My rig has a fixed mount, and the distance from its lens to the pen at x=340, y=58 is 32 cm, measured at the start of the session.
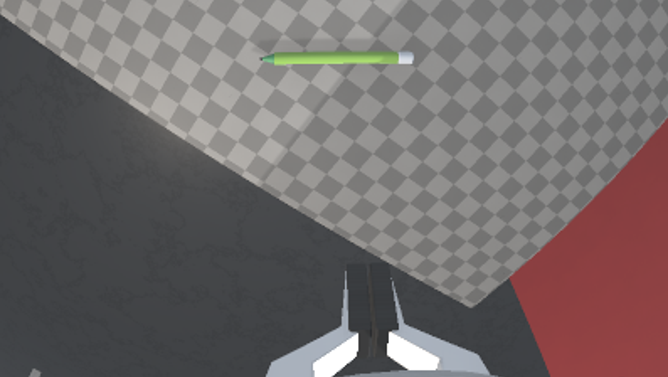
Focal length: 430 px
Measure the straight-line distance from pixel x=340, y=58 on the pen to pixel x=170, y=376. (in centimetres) approx. 182.9 cm
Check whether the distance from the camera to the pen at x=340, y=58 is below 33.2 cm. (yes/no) yes
